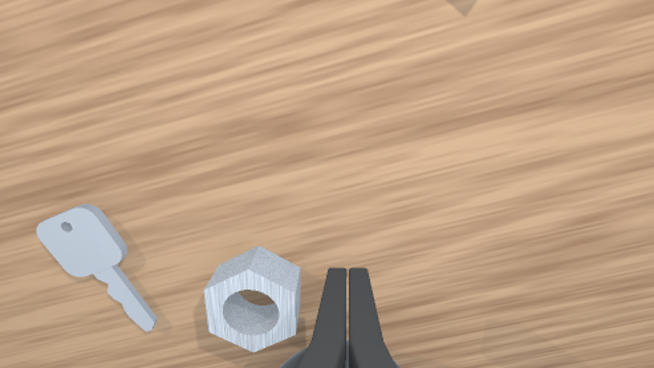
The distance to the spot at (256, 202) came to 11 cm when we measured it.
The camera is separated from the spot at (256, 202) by 11 cm.
